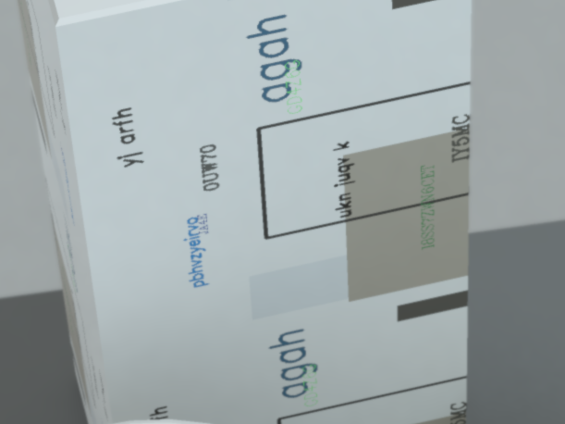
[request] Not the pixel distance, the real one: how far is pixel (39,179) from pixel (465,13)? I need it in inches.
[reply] 55.8 inches
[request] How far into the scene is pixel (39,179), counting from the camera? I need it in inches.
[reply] 74.9 inches
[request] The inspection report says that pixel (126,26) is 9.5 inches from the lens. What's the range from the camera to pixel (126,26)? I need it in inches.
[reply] 9.5 inches
